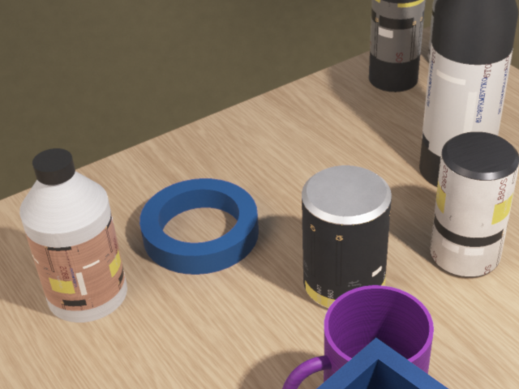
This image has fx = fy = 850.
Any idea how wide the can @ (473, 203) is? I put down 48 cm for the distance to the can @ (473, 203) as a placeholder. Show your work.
Depth ≈ 73.1 cm
Edges: (436, 199), (510, 208)
Apparent span = √((510 - 436)² + (208 - 199)²) = 75 px
Actual span = depth × apparent span / focal length = 73.1 × 75 / 850 = 6.5 cm
